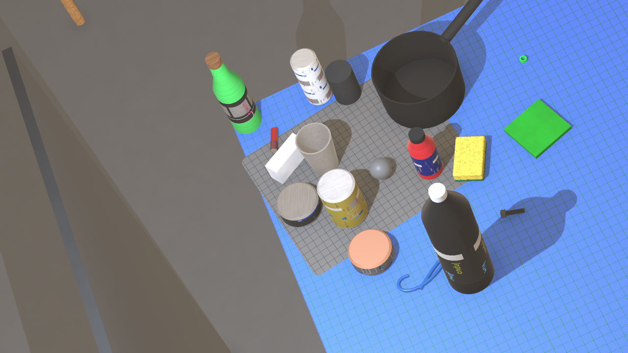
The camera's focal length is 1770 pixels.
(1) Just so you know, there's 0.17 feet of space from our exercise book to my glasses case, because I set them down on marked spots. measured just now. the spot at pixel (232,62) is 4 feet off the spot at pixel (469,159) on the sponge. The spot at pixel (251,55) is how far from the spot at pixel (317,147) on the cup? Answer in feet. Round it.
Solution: 4
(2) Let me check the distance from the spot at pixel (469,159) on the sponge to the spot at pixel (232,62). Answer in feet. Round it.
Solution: 4
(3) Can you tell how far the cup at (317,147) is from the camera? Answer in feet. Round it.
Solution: 9
